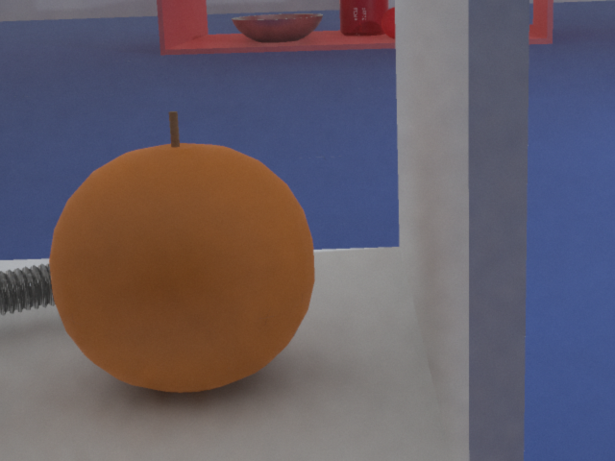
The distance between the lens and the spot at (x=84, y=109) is 1018 millimeters.
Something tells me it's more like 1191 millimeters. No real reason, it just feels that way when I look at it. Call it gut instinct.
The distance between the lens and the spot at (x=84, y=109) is 1018 millimeters.
